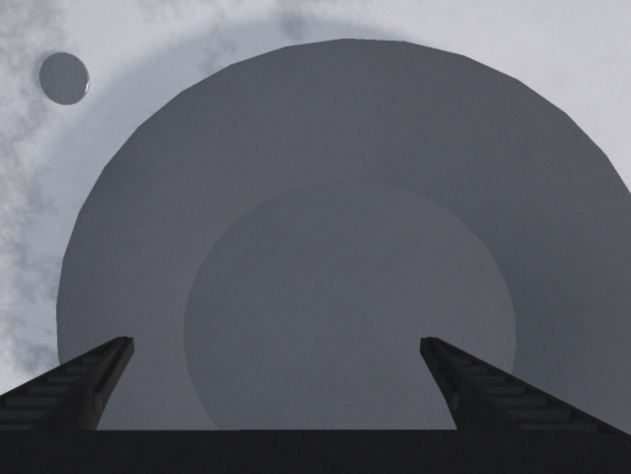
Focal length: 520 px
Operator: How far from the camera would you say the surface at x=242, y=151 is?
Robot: Somewhere near 22 centimeters.
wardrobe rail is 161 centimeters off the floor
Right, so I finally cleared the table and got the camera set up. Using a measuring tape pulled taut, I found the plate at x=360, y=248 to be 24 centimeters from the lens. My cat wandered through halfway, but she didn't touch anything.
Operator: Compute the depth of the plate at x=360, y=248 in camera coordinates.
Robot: It's 24 centimeters away.
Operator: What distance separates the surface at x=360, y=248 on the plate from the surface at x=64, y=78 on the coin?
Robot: I get 15 centimeters.
